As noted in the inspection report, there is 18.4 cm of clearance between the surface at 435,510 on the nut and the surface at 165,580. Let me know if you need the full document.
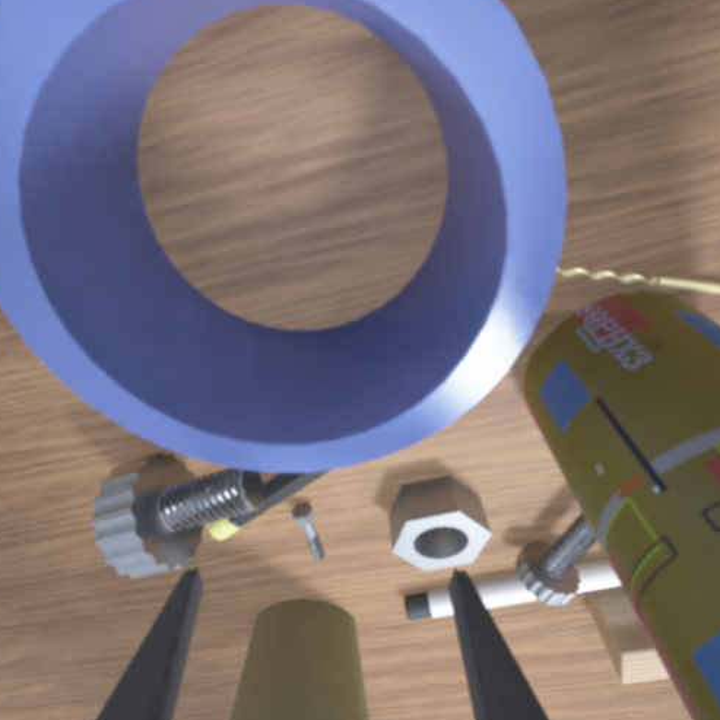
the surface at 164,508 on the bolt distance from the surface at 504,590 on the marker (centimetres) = 20.6
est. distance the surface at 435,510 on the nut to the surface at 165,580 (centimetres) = 18.4
